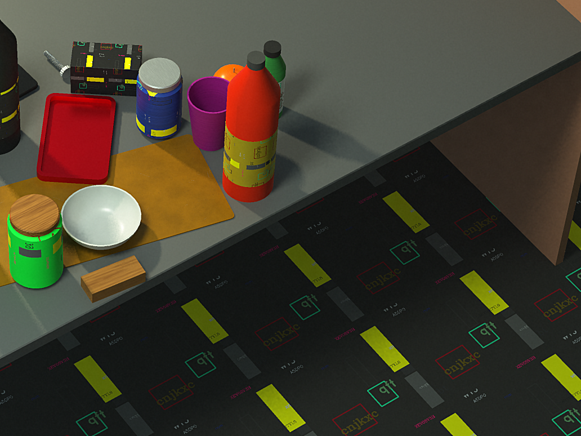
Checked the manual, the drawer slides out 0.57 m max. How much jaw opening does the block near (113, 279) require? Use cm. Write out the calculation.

Distance ≈ 400.3 cm
Edges: (108, 266), (118, 292)
Apparent size = √((118 − 108)² + (292 − 266)²) = 28 px
Focal length ≈ 2430 px
True size = distance × apparent size / focal length = 400.3 × 28 / 2430 = 4.6 cm
